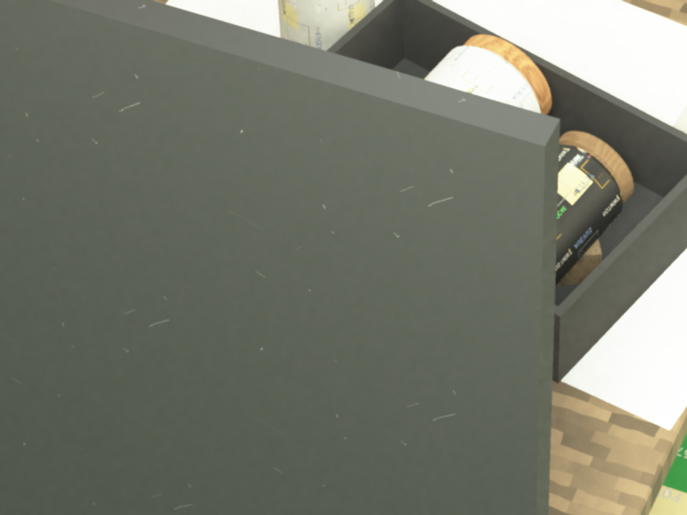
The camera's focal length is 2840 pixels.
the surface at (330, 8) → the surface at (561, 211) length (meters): 0.27
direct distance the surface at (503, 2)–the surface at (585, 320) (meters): 0.38
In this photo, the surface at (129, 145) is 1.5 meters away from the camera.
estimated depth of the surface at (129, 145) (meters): 1.5
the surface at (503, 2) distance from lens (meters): 2.28
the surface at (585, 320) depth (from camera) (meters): 2
